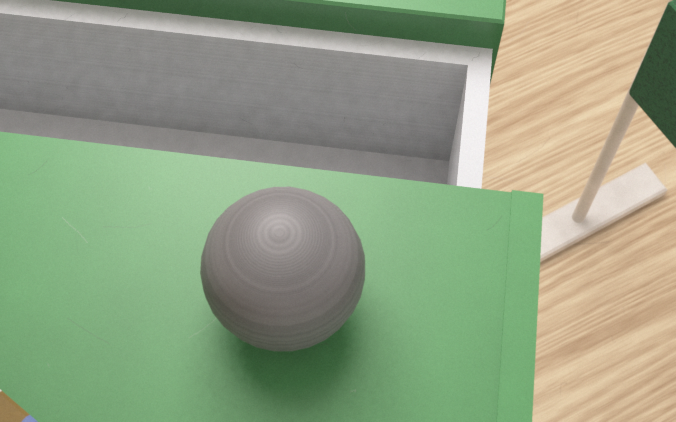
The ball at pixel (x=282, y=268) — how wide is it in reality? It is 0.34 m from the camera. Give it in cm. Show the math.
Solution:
Depth ≈ 34.0 cm (from the question)
Opposite edges: (200, 269), (365, 269)
Size in pixels = 365 - 200 = 165 px
Focal length ≈ 1030 px
True size = depth * size in pixels / focal length = 34.0 * 165 / 1030 = 5.4 cm
